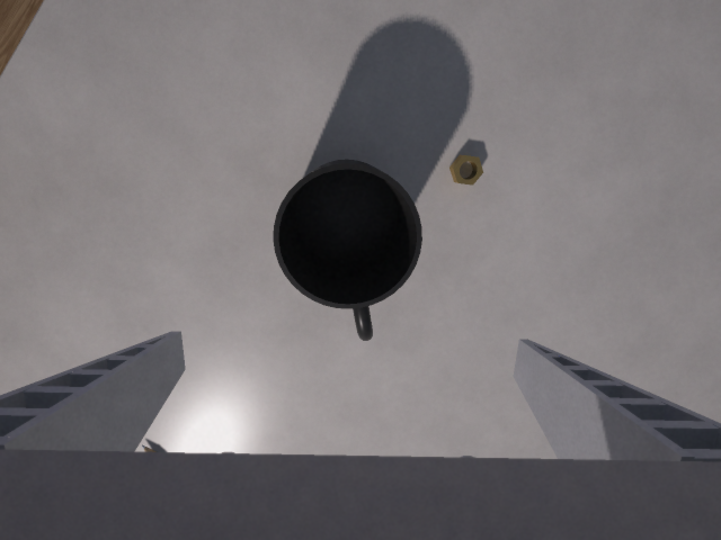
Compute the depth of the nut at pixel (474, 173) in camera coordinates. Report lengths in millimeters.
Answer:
The depth of the nut at pixel (474, 173) is 271 mm.
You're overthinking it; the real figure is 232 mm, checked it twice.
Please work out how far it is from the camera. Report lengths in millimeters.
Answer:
The distance from the camera to the nut at pixel (474, 173) is 232 mm.
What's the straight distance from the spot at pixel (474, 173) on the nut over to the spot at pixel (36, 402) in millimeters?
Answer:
The straight-line distance between the spot at pixel (474, 173) on the nut and the spot at pixel (36, 402) is 223 mm.
